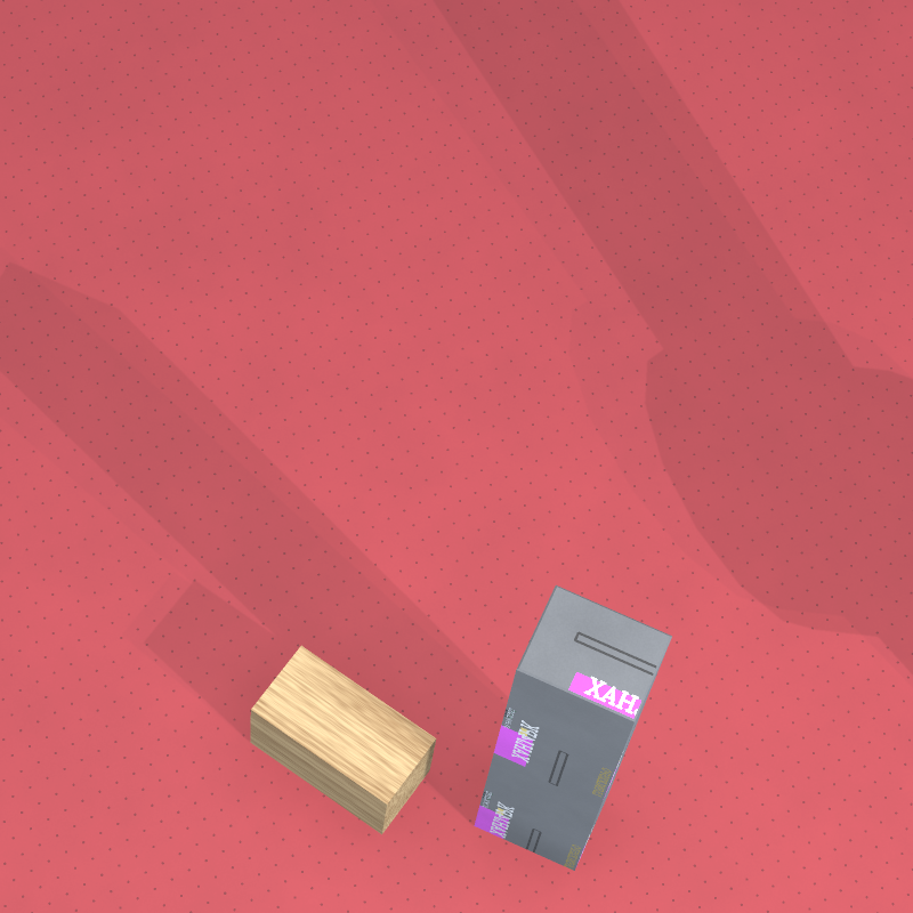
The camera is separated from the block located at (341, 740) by 1176 mm.
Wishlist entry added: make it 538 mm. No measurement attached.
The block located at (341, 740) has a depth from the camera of 1176 mm.
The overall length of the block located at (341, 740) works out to 77 mm.
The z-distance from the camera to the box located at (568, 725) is 1056 mm.
